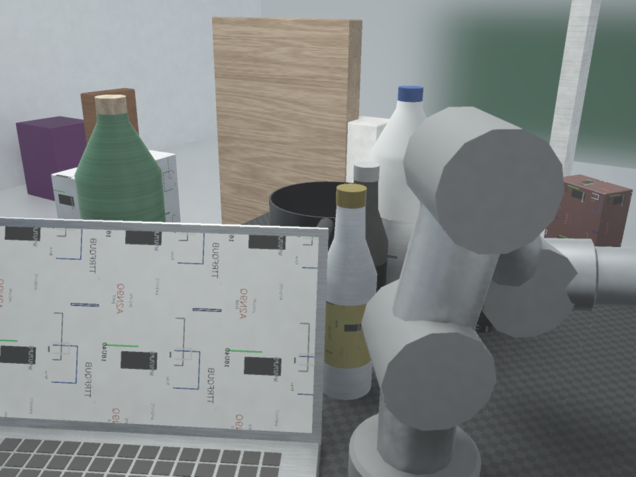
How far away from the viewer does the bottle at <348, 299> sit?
approximately 59.3 cm
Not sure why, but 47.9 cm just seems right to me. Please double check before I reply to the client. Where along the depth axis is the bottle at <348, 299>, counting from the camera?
approximately 59.3 cm
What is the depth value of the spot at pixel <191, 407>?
approximately 56.2 cm
